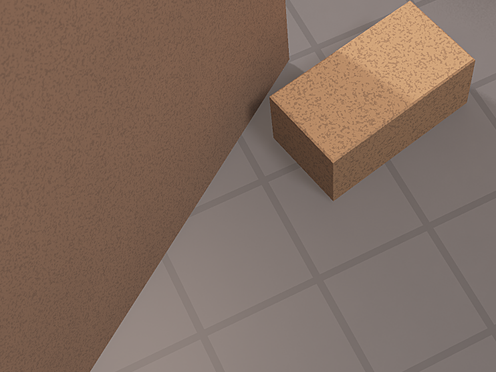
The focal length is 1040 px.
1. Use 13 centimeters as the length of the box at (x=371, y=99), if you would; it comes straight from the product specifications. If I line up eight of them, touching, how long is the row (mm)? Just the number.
1040
